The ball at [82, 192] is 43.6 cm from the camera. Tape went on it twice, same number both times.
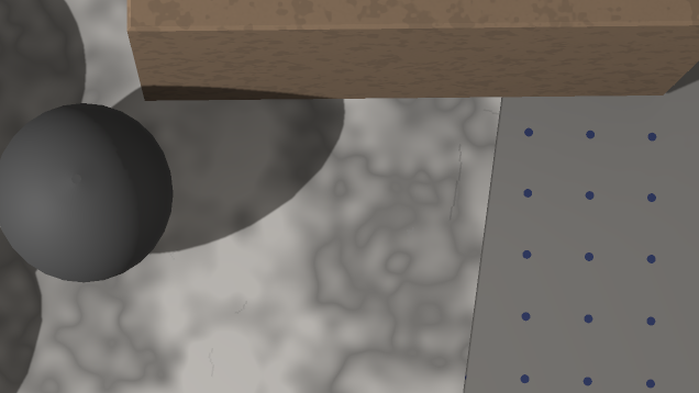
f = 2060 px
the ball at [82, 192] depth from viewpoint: 43.6 cm
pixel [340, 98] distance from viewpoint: 48.1 cm
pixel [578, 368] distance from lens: 47.6 cm
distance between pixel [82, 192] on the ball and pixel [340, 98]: 7.4 cm
